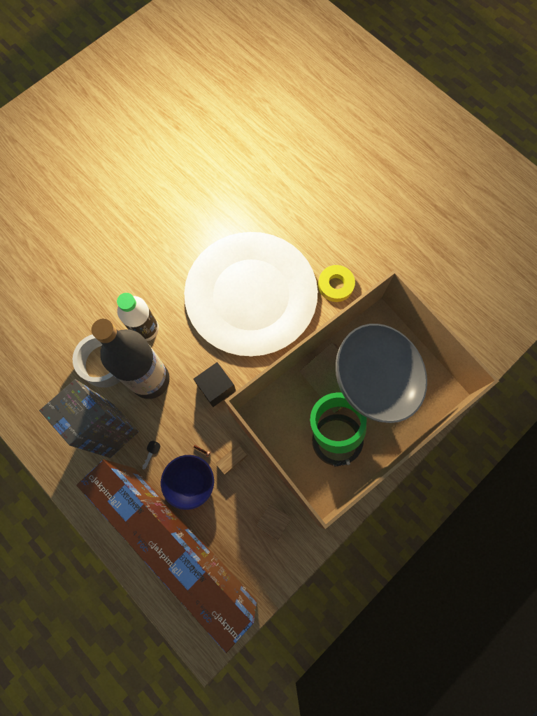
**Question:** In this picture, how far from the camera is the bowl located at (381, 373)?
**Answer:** Seen from the camera, the bowl located at (381, 373) lies at a depth of 93.1 centimeters.

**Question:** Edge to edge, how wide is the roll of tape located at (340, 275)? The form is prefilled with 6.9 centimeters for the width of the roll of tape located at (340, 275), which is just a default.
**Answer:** The width of the roll of tape located at (340, 275) is 7.1 centimeters.

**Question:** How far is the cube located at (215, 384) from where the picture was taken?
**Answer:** The camera is separated from the cube located at (215, 384) by 96.3 centimeters.

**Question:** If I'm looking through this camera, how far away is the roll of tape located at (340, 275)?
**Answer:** The camera sees the roll of tape located at (340, 275) at a depth of 105.9 centimeters.

